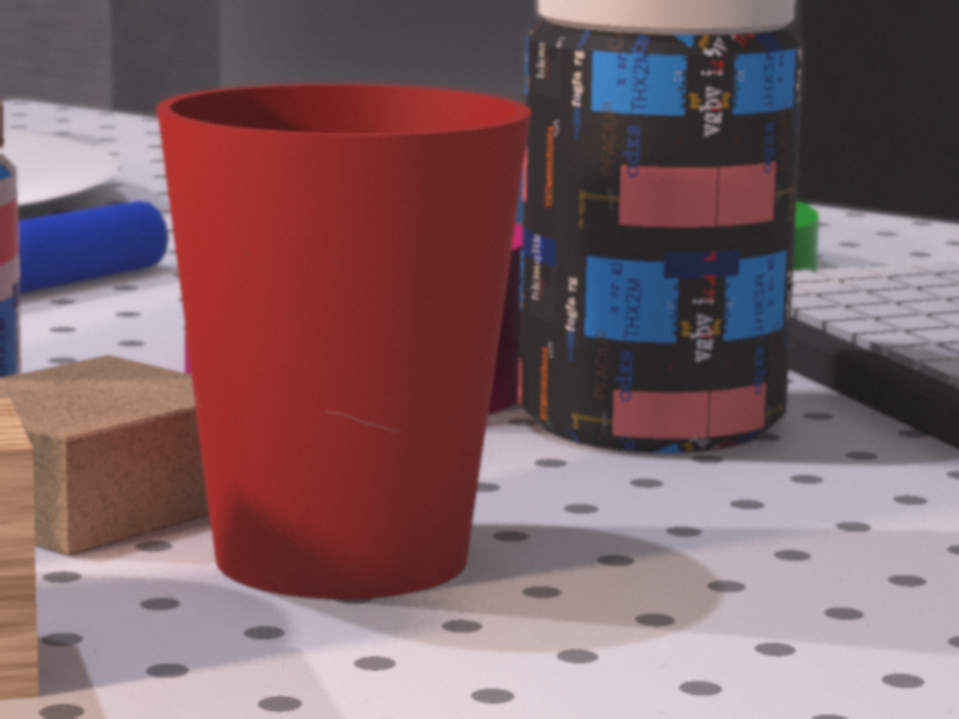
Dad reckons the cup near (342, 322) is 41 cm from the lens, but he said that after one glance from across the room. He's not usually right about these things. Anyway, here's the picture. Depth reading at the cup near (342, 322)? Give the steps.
Actual span ≈ 7.2 cm
Endpoints: (188, 341), (498, 341)
Apparent span = 498 − 188 = 310 px
Focal length ≈ 2630 px
Distance = focal length × actual span ÷ apparent span = 2630 × 7.2 ÷ 310 = 61.1 cm
